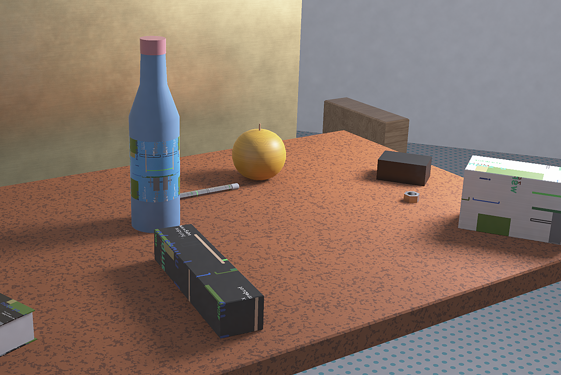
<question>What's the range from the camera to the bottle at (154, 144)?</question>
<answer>98.9 centimeters</answer>
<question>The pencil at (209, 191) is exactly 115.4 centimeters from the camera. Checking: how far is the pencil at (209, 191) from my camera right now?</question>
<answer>115.4 centimeters</answer>
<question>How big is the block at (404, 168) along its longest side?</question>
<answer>7.6 centimeters</answer>
